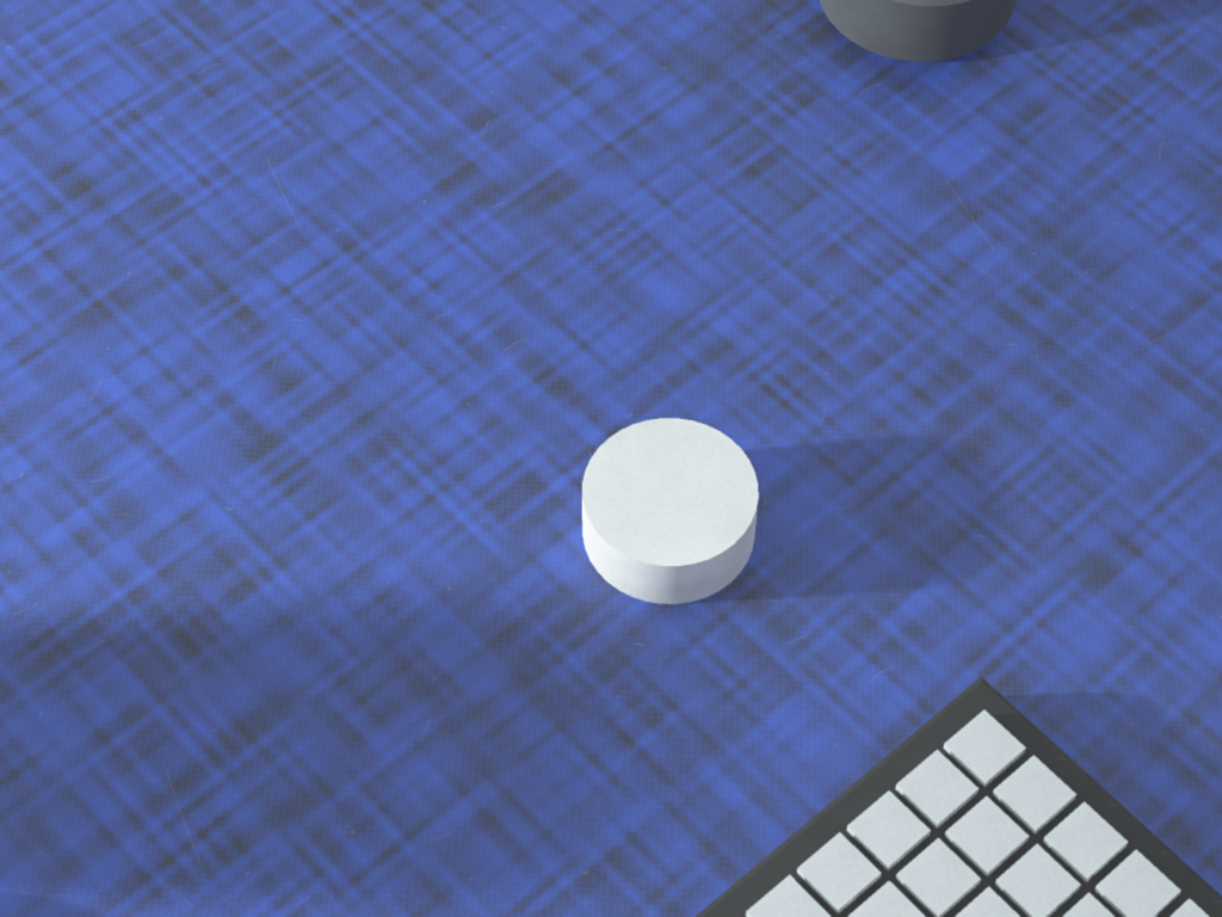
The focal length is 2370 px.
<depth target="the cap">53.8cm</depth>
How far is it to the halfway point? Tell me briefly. That comes to 26.9cm.
